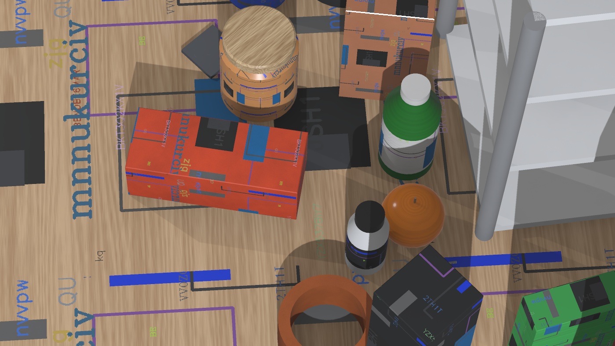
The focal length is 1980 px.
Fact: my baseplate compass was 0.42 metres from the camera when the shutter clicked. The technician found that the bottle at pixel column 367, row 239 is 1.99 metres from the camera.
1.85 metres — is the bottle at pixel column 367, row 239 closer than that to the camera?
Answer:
no
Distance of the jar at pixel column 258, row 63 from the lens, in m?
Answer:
2.04 metres
